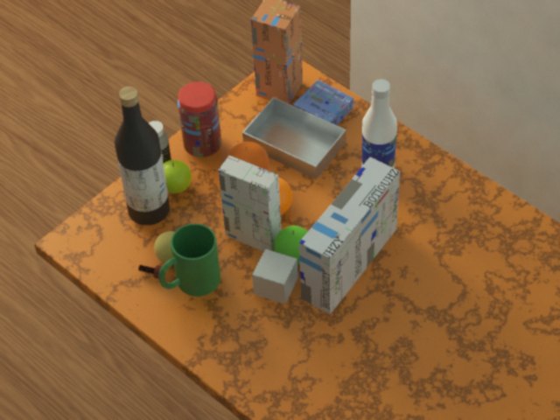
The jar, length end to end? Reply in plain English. close to 0.14 m
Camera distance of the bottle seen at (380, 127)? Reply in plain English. The bottle seen at (380, 127) sits about 2.28 m away.
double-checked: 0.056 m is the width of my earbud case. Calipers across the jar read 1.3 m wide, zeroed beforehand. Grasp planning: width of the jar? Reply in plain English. About 0.07 m, going by the photo. Is 1.3 m a typo?
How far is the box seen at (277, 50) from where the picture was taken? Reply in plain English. It's 2.42 m away.
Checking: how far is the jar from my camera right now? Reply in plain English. Maybe 2.37 m.
